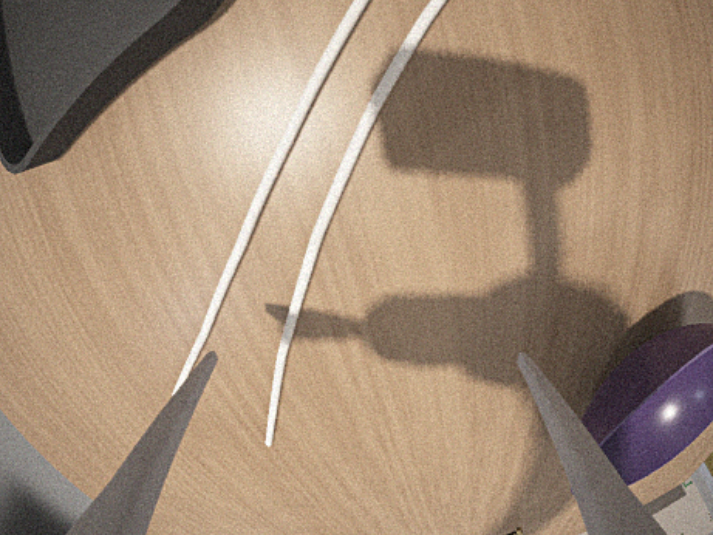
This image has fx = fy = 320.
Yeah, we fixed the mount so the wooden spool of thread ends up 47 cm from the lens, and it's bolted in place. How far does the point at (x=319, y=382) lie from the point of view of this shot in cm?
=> The camera is 15.3 cm from the point at (x=319, y=382).
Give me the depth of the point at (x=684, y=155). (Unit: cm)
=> Close to 9 cm.
